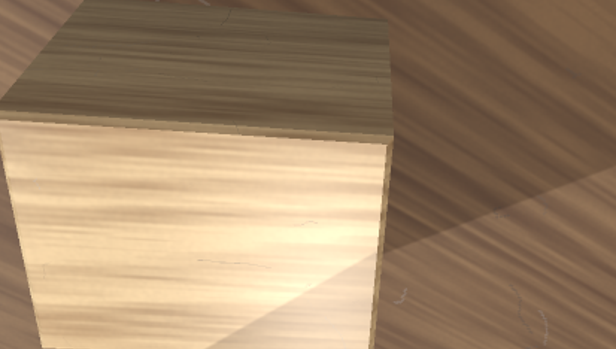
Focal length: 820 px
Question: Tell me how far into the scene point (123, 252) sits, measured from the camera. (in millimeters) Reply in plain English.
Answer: Looks like 97 millimetres.

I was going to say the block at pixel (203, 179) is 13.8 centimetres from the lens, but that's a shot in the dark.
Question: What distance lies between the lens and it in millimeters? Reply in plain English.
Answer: Approximately 92 millimetres.

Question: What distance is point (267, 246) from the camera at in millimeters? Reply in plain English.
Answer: 96 millimetres, roughly.

